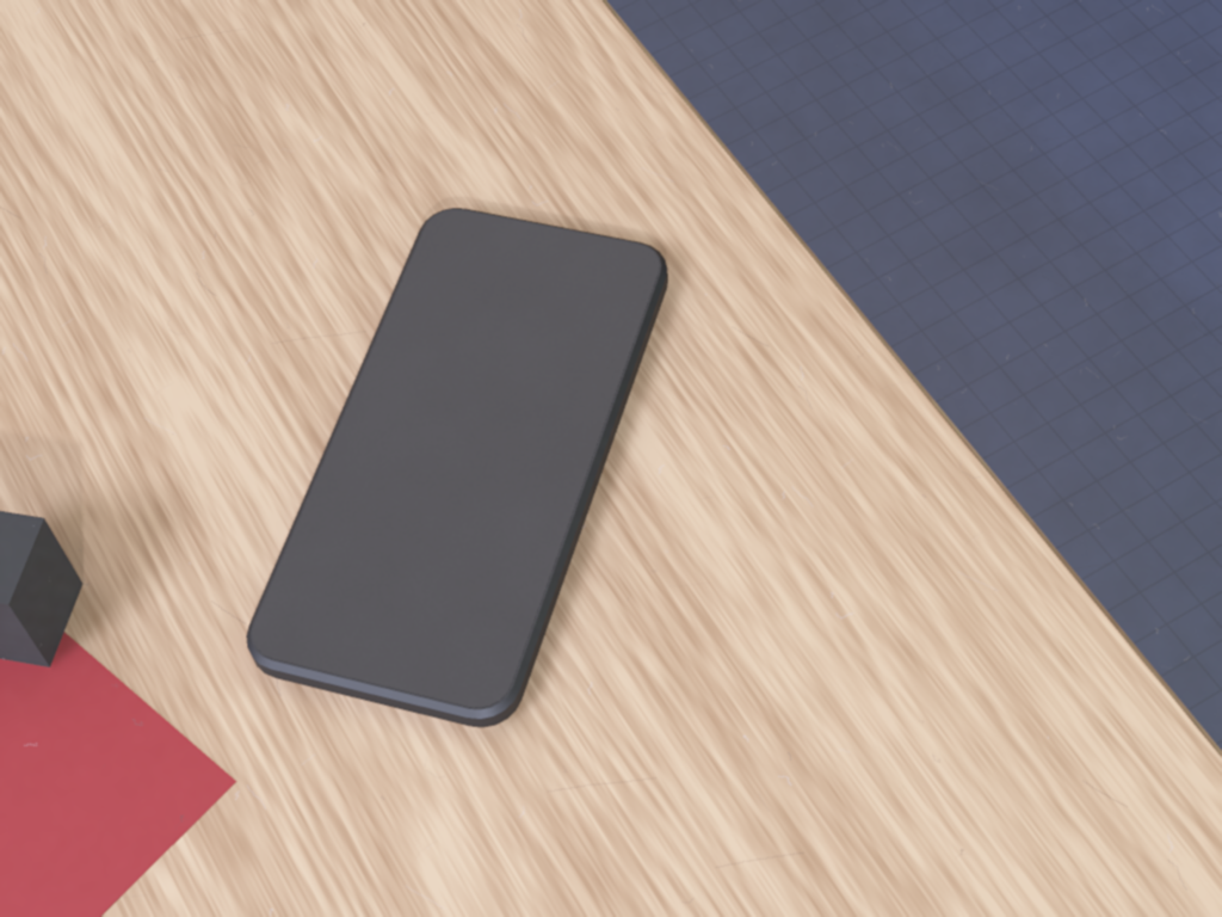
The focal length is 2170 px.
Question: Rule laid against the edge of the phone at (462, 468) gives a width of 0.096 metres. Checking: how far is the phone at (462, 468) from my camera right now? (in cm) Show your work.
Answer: Physical size = 9.6 cm (given)
Edges: (338, 417), (589, 506)
Apparent size = sqrt((589 - 338)^2 + (506 - 417)^2) = 266 px
Distance from the camera = focal length * physical size / apparent size = 2170 * 9.6 / 266 = 78.3 cm
